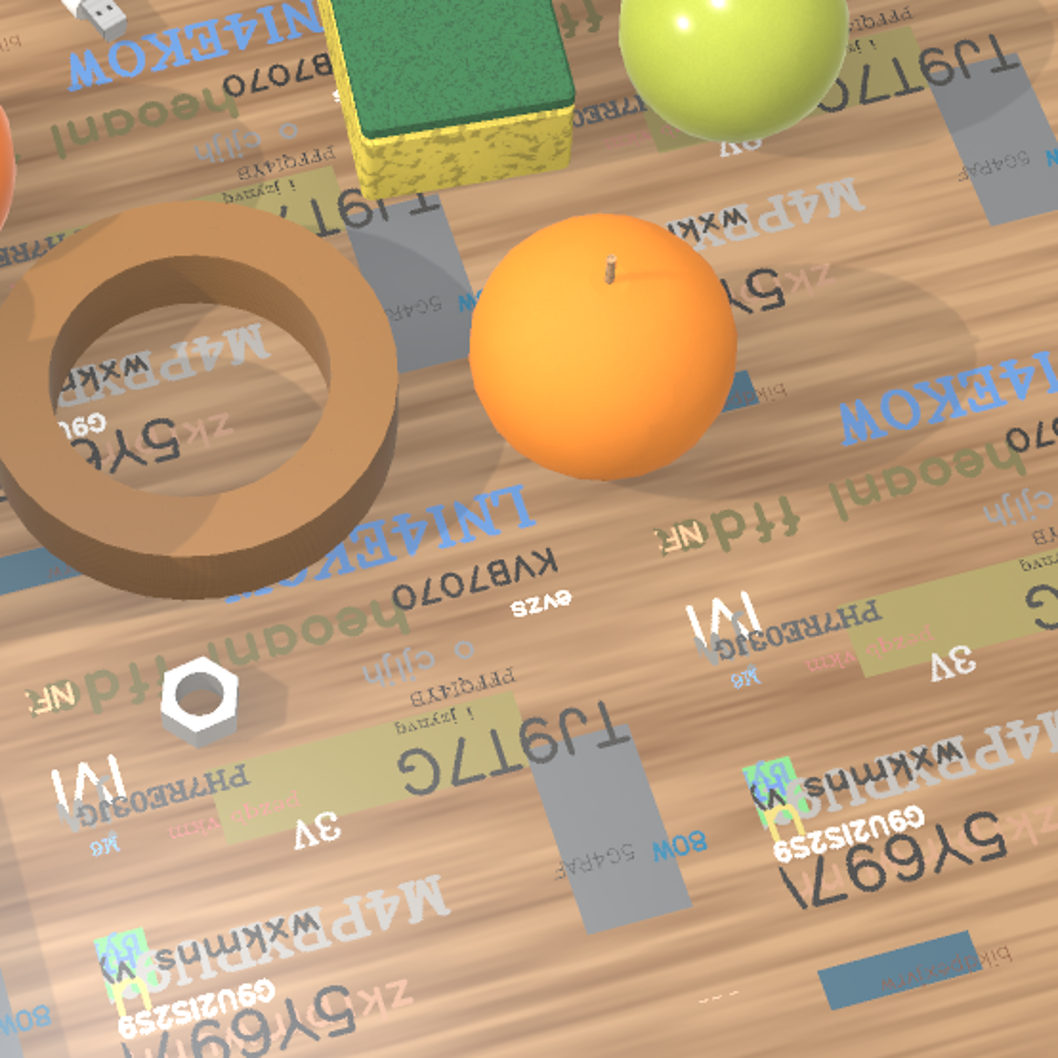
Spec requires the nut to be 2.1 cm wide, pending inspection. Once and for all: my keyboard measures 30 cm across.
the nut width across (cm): 1.9
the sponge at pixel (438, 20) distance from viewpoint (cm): 102.8
